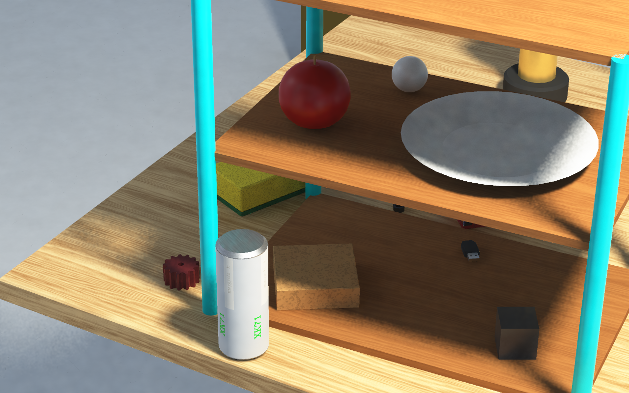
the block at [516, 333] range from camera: 154cm
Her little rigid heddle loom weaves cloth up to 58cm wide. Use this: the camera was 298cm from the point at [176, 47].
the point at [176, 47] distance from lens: 298cm
